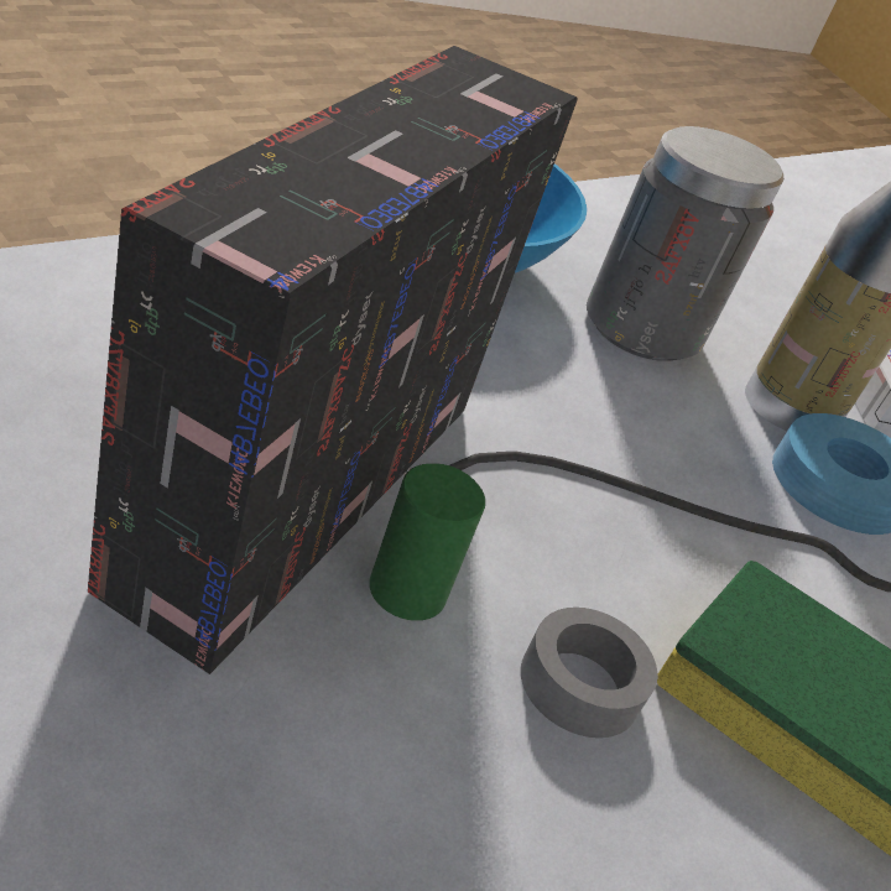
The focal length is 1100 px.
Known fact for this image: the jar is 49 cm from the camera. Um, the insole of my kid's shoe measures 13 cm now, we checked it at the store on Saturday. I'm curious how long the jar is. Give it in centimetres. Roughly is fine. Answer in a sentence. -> Along its longest axis, the jar measures 11 cm.
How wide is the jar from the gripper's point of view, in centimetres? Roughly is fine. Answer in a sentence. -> The jar measures 6 cm across.
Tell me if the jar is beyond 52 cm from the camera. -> no
